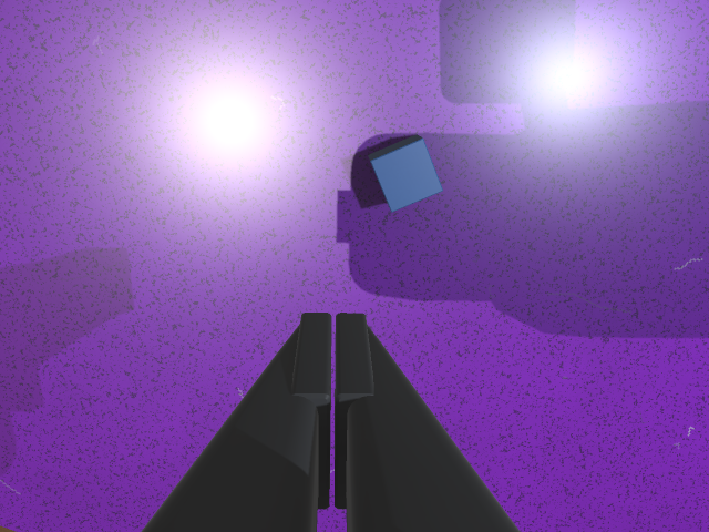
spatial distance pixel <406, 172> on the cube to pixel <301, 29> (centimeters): 6.6
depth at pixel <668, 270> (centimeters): 24.7
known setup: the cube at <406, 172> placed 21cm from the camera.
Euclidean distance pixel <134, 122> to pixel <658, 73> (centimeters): 19.9
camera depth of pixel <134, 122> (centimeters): 22.3
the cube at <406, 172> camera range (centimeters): 21
